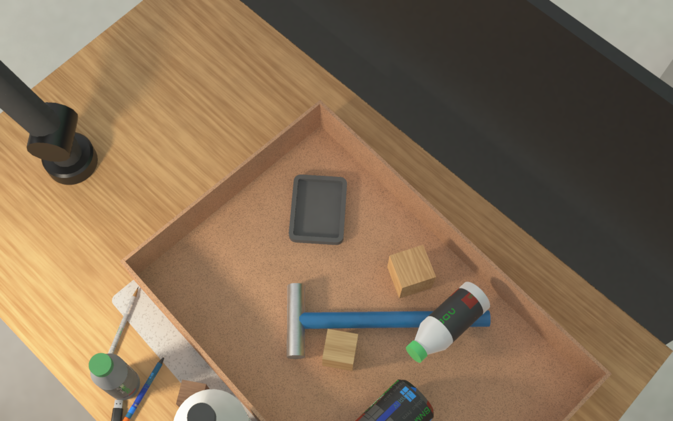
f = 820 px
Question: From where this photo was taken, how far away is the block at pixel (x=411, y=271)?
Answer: approximately 121.6 centimeters

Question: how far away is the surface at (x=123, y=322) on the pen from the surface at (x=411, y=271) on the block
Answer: approximately 44 centimeters

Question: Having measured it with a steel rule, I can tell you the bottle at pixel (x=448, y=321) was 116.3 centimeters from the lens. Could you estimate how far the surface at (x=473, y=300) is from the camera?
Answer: approximately 118.1 centimeters

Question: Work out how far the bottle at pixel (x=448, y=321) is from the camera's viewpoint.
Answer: 116.3 centimeters

